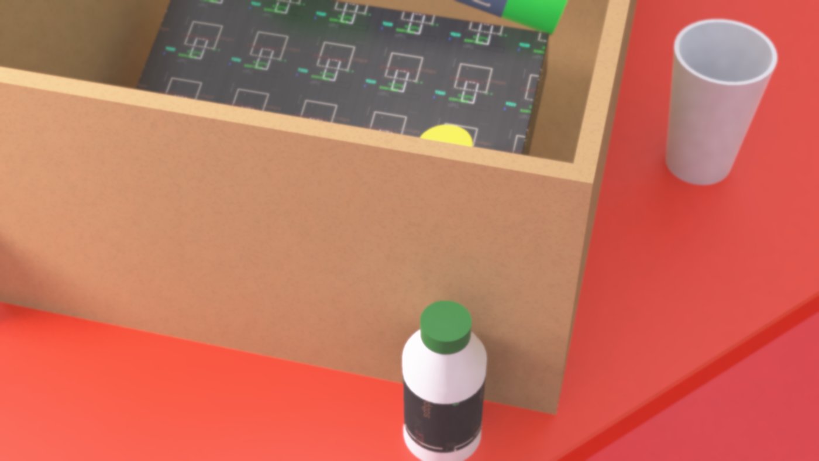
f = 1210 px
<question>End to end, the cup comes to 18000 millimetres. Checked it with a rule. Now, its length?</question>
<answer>Roughly 124 millimetres. The 18000 millimetres figure must have the wrong number or unit.</answer>
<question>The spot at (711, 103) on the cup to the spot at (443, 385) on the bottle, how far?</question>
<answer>309 millimetres.</answer>
